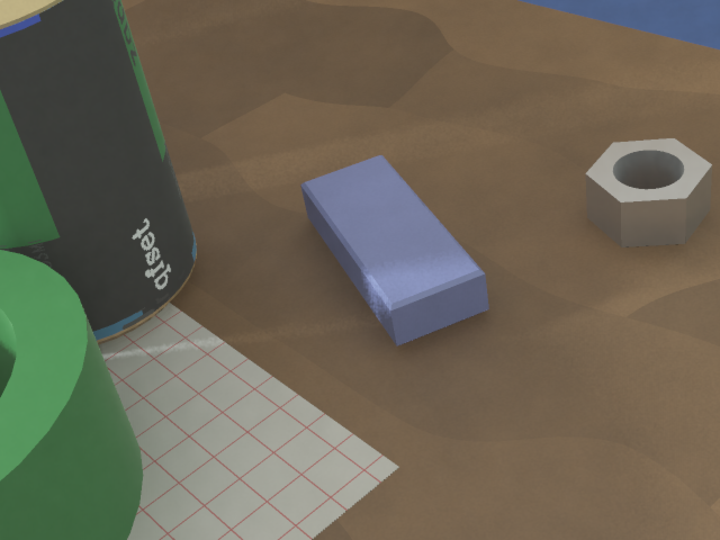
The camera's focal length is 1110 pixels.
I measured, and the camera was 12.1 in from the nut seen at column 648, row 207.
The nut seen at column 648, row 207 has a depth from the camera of 12.1 in.
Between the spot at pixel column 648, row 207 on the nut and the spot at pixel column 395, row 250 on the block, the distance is 2.8 in.
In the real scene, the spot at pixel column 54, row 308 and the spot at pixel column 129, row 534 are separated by 2.2 in, point to point.
